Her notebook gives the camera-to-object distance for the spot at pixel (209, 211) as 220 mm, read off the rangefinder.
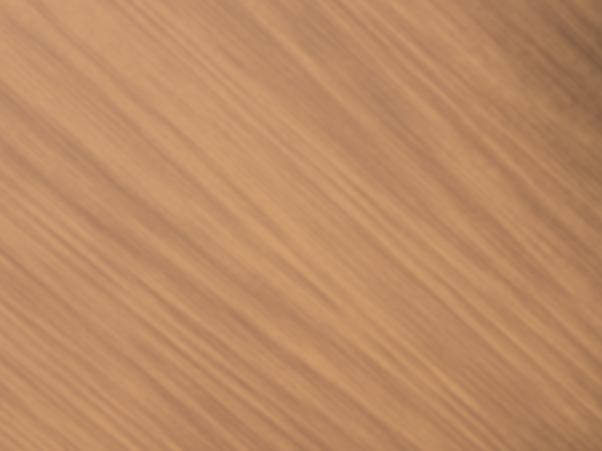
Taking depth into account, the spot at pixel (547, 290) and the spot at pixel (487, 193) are 19 mm apart.
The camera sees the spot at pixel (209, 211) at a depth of 220 mm.
